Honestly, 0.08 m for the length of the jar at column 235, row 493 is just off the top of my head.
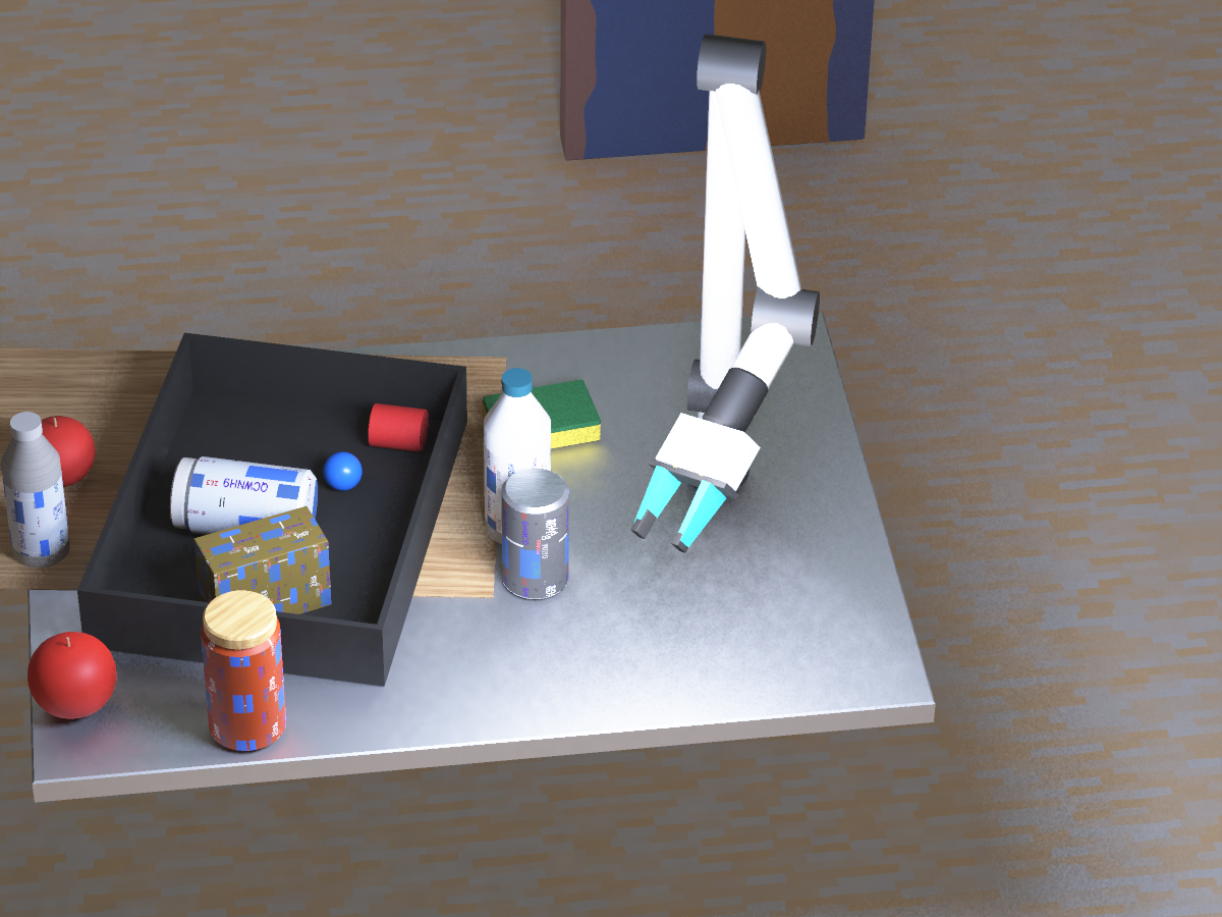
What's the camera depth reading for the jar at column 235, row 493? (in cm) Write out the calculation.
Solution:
Real size ≈ 14.4 cm
Edges: (171, 491), (316, 509)
Apparent size = √((316 - 171)² + (509 - 491)²) = 146 px
Focal length ≈ 3670 px
Depth = focal length × real size / apparent size = 3670 × 14.4 / 146 = 362.0 cm
